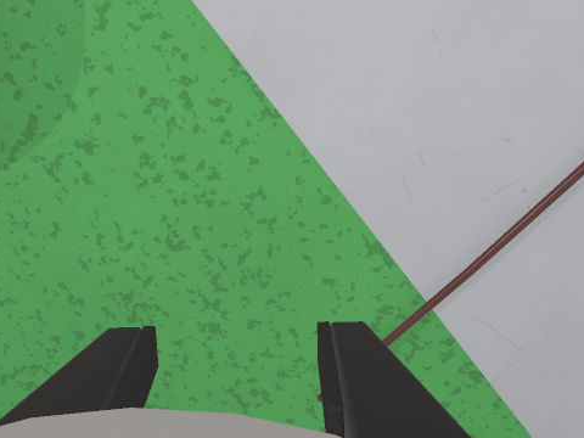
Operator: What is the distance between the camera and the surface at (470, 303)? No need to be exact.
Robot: Approximately 27cm.
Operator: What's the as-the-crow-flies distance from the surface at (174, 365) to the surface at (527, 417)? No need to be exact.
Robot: Approximately 15cm.
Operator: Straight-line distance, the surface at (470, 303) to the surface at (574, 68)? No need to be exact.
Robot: Approximately 9cm.
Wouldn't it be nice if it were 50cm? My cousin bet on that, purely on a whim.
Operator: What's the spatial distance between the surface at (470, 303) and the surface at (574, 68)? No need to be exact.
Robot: Approximately 9cm.
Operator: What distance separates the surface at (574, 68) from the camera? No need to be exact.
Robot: Approximately 22cm.
